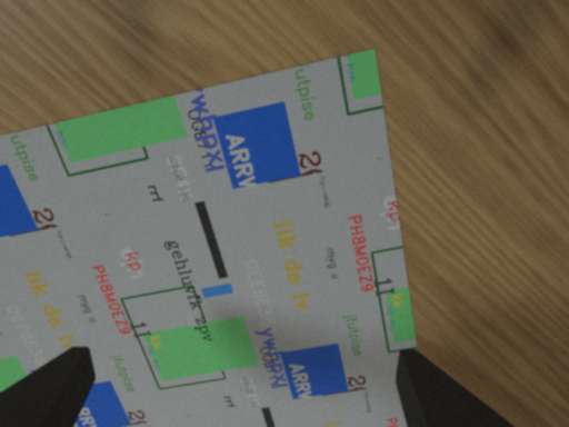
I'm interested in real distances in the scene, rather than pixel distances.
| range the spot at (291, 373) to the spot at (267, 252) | 51 millimeters |
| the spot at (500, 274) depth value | 152 millimeters |
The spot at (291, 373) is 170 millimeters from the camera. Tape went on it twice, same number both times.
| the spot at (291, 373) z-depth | 170 millimeters |
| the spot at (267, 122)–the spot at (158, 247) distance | 55 millimeters |
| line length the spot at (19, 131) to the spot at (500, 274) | 158 millimeters |
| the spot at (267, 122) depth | 134 millimeters |
